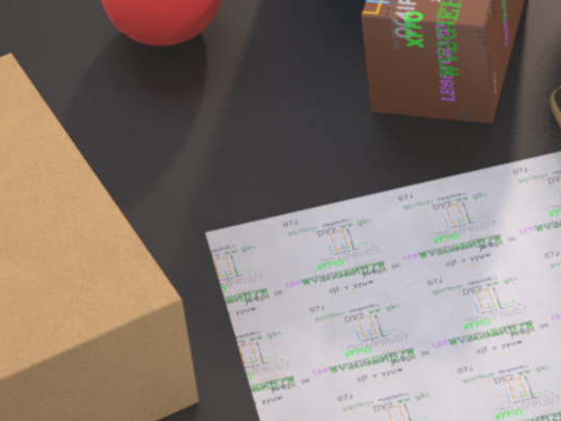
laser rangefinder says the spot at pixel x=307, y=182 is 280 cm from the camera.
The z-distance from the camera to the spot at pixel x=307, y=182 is 280 cm.
